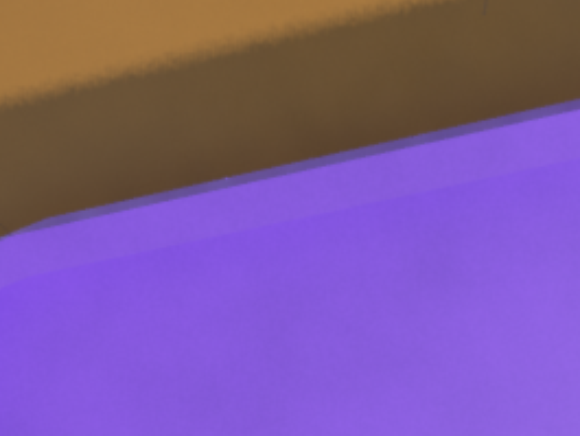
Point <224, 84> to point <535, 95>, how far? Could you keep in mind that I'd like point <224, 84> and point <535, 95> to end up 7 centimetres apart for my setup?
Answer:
~5.4 centimetres.
